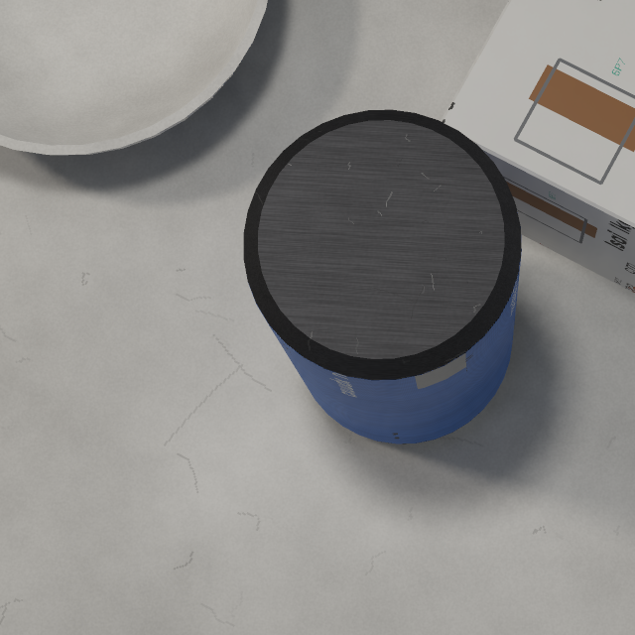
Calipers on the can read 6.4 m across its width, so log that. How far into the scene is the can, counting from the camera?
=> 38.4cm
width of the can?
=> That 6.4 m doesn't fit this picture. I'd estimate 6.4cm.
